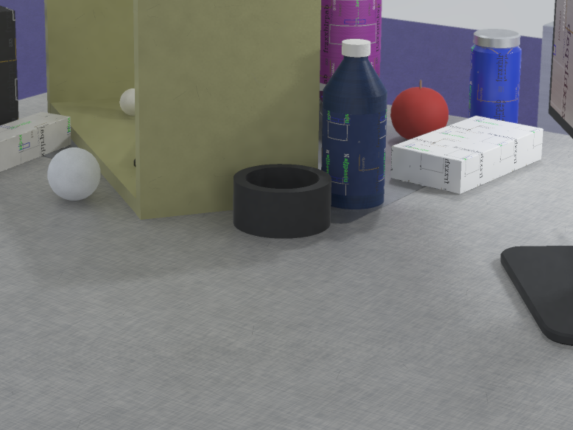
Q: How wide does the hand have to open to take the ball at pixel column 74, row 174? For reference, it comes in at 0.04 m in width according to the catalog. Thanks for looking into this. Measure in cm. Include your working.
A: Physical span = 4.0 cm (your figure)
So the width is 4.0 cm.
